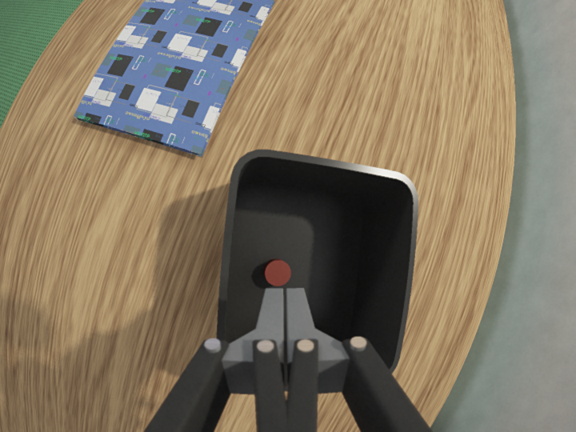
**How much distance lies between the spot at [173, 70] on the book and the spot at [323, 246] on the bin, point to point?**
I get 7.4 in.

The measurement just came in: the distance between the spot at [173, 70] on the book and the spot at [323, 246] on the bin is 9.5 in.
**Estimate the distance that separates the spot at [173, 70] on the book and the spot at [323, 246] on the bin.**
9.5 in

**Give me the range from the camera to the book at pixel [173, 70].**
9.7 in.

